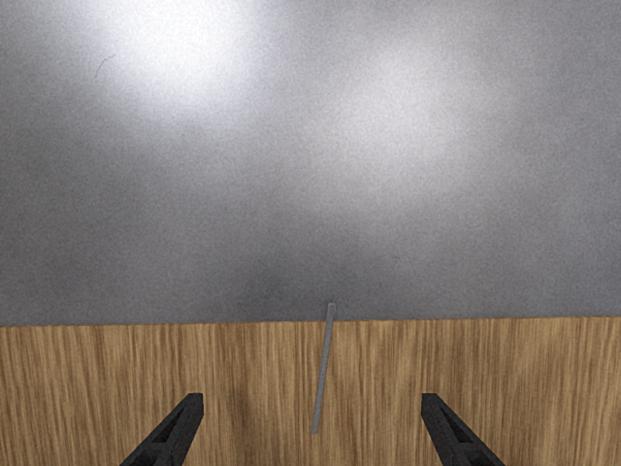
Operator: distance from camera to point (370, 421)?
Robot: About 15.9 centimetres.
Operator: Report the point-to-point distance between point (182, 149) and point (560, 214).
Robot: About 14.5 centimetres.
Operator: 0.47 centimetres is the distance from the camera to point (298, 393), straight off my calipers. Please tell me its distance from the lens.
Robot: That 0.47 centimetres doesn't fit this picture. I'd estimate 15.8 centimetres.
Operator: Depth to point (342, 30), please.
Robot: About 14 centimetres.
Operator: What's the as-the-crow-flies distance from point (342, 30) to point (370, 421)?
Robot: About 15.1 centimetres.
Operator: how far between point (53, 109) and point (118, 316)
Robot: About 8.2 centimetres.
